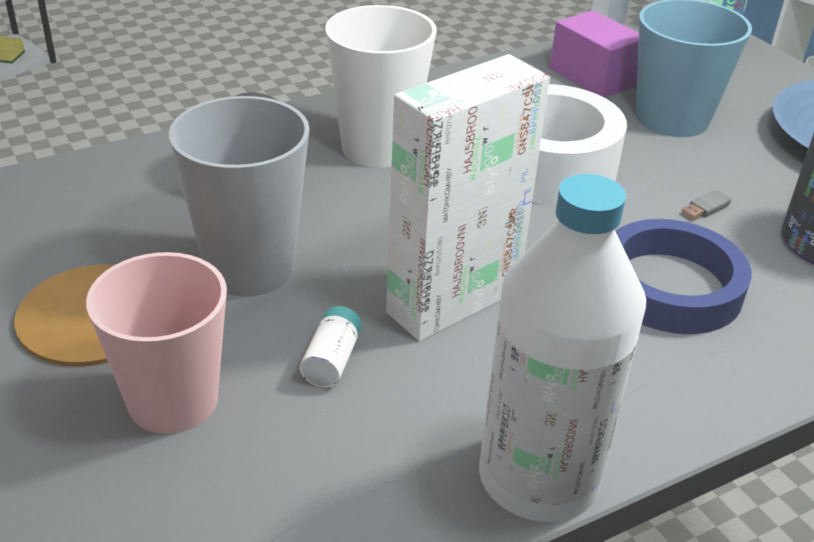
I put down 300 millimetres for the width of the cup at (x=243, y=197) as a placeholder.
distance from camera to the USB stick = 776 millimetres.
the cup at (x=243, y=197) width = 78 millimetres.
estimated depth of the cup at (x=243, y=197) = 627 millimetres.
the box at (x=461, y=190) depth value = 601 millimetres.
